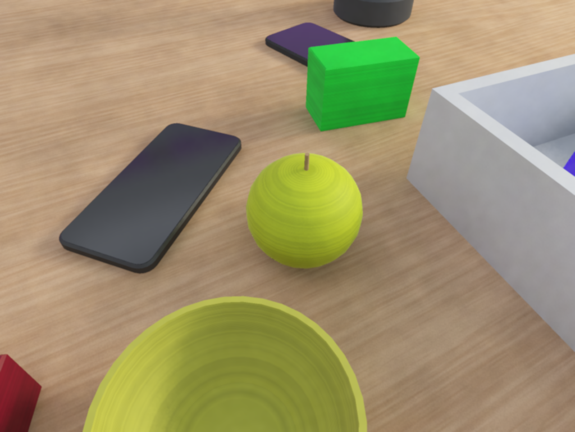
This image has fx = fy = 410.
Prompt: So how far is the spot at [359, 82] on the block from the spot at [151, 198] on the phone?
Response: 0.186 m

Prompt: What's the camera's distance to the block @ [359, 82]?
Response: 0.332 m

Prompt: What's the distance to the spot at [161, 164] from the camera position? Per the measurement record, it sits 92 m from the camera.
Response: About 0.311 m, going by the photo. Is 92 m a typo?

